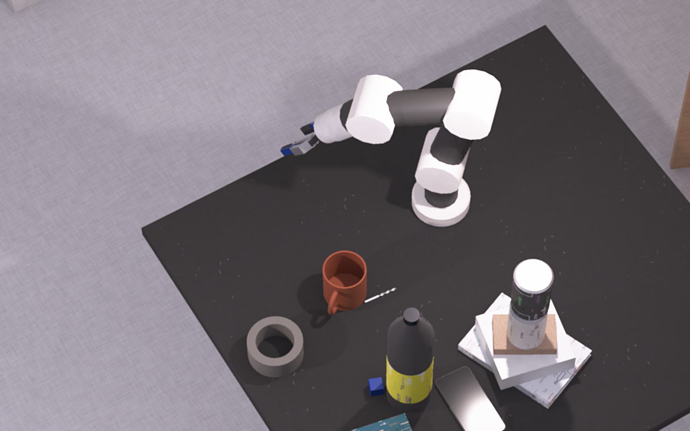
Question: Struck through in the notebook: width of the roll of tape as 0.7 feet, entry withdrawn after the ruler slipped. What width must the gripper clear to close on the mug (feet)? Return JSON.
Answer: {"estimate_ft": 0.3}

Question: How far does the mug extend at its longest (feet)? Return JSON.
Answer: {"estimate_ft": 0.4}

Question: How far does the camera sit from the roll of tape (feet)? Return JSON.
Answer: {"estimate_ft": 14.3}

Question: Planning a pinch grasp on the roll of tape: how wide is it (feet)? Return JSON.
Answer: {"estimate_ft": 0.4}

